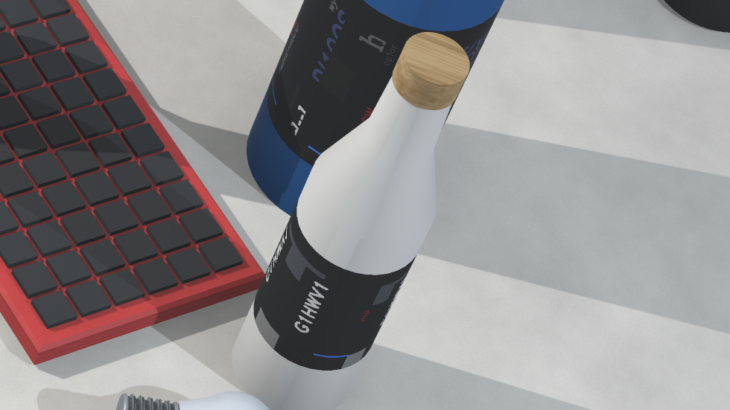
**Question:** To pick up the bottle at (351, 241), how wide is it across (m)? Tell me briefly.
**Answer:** The bottle at (351, 241) measures 0.06 m across.

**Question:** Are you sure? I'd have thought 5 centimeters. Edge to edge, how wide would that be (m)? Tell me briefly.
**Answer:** The span of the bottle at (351, 241) from edge to edge is 0.06 m.

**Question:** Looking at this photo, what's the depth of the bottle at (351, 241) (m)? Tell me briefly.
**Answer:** The camera sees the bottle at (351, 241) at a depth of 1.43 m.

